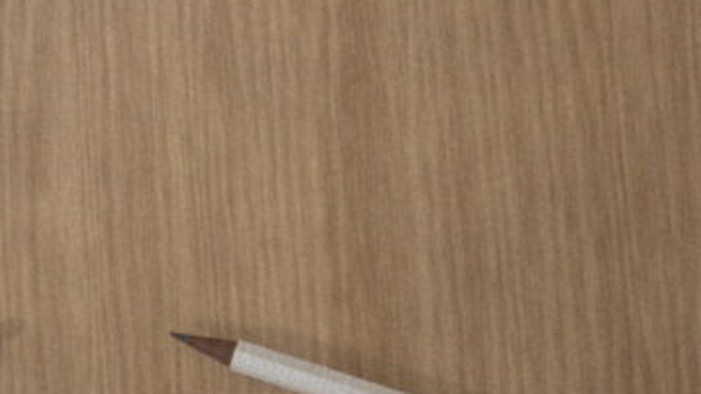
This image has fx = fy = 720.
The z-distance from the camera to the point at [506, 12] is 24cm.
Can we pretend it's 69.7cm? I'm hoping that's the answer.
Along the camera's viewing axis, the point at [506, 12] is 24cm out.
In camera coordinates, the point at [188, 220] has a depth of 23.7cm.
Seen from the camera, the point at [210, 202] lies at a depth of 23.7cm.
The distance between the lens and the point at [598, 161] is 23.9cm.
